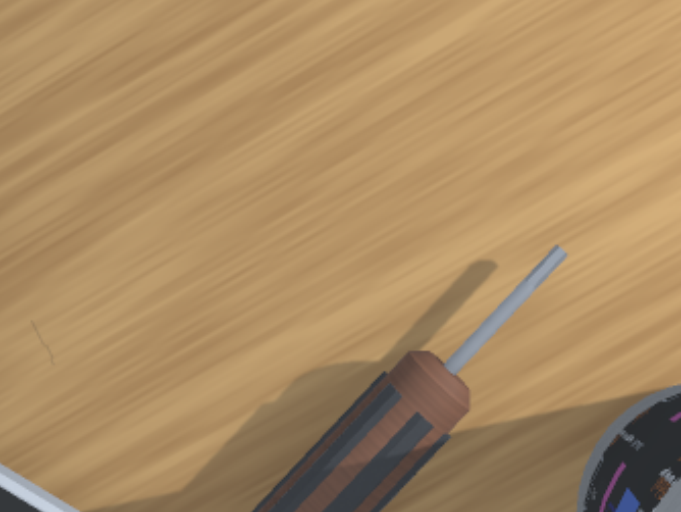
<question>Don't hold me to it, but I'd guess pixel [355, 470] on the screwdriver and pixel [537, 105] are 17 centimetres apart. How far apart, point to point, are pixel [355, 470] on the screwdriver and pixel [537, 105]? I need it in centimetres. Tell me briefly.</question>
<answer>Estimated: 9 centimetres.</answer>
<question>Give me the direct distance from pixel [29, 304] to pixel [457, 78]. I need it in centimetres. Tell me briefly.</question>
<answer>About 11.4 centimetres apart.</answer>
